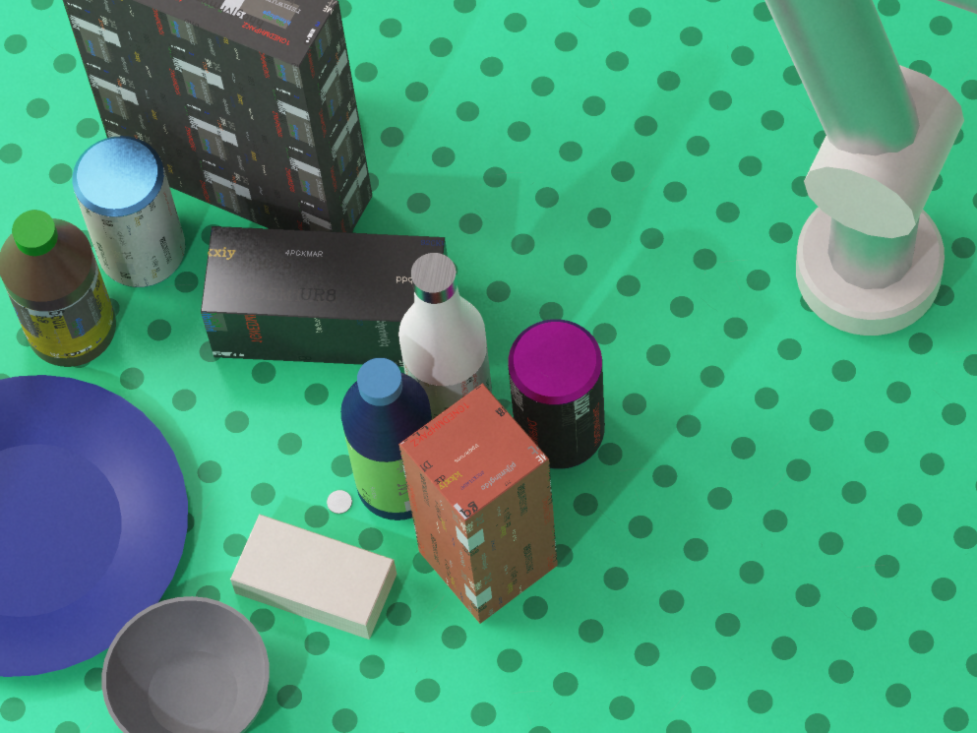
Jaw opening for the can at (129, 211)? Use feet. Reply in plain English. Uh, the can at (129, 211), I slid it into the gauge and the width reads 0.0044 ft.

0.0044 ft can't be right. It looks like about 0.2 ft.

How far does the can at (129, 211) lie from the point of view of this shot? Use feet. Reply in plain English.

About 7.4 ft from the camera.

